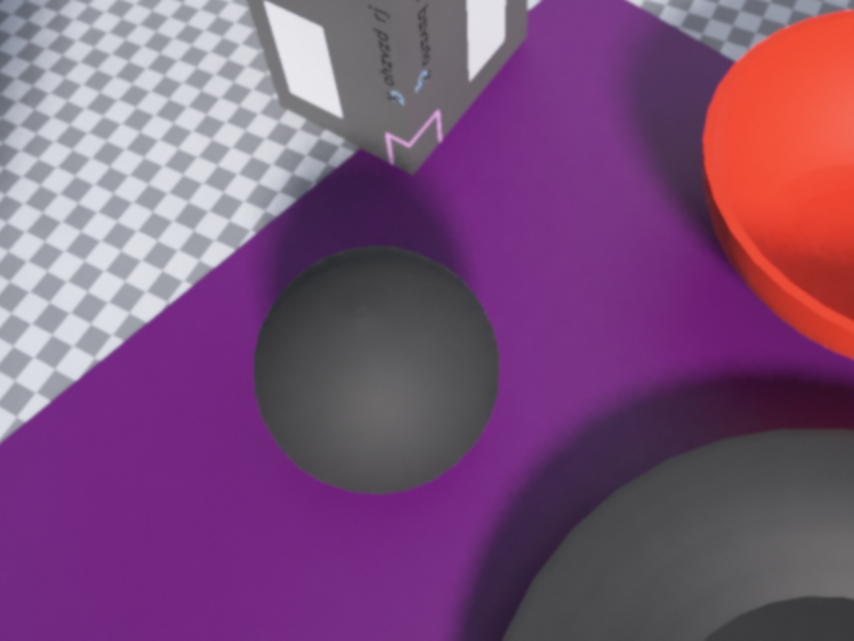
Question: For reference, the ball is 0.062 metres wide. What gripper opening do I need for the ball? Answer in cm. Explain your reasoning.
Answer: True size = 6.2 cm (from the question)
So the width is 6.2 cm.
